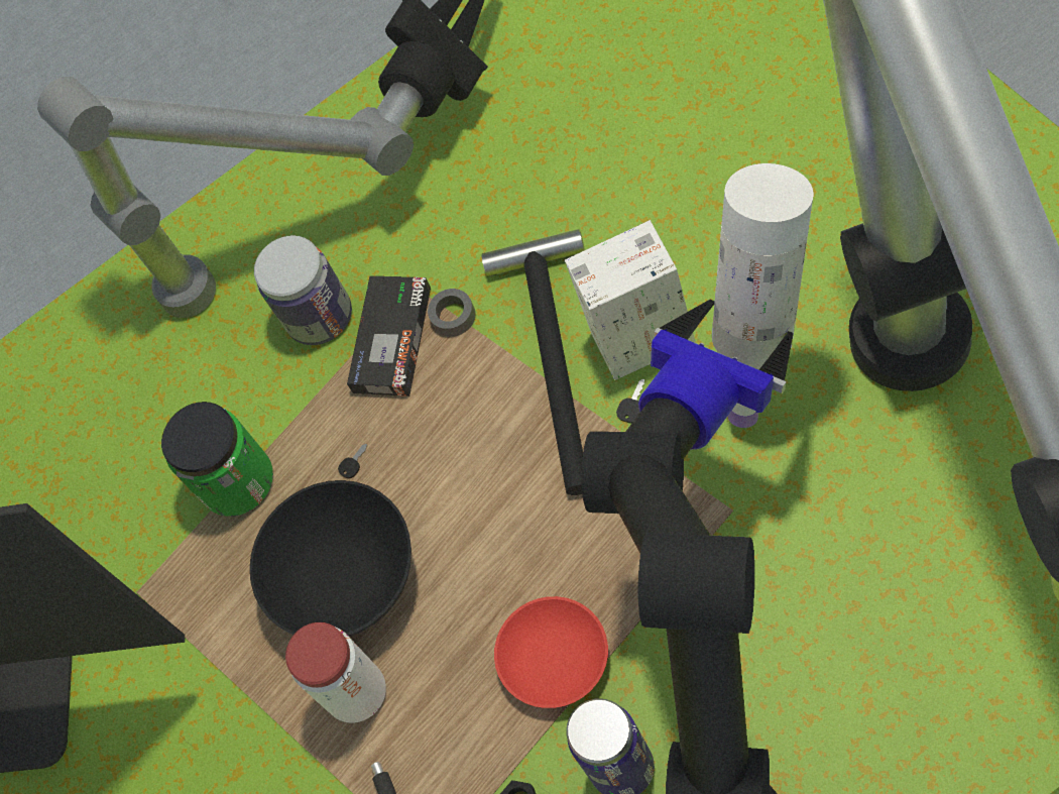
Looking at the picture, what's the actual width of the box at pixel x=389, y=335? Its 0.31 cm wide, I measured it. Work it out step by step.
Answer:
0.31 cm can't be right, so I'll go by the picture.
Depth ≈ 188.0 cm
Opposite edges: (358, 329), (420, 341)
Span in the image = √((420 - 358)² + (341 - 329)²) = 63 px
Focal length ≈ 1720 px
True span = depth × span in the image / focal length = 188.0 × 63 / 1720 = 6.9 cm
